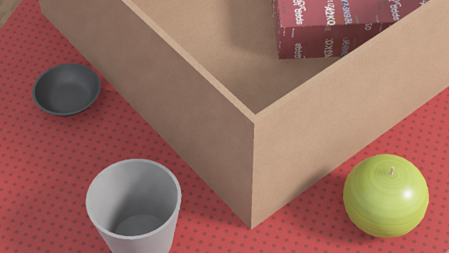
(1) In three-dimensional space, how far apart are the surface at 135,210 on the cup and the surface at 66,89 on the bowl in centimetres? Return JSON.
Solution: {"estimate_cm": 18.8}
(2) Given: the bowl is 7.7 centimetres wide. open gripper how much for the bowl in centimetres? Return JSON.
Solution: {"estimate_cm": 7.7}
